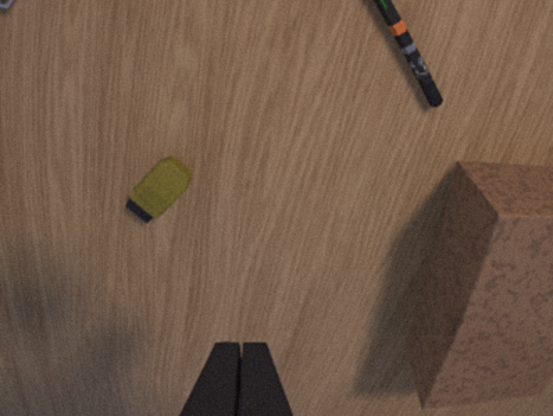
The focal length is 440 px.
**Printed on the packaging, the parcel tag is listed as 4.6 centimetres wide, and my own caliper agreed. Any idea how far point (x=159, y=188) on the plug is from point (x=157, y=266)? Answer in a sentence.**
It comes to 6.1 centimetres.

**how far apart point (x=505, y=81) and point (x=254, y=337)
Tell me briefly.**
Looks like 21.7 centimetres.

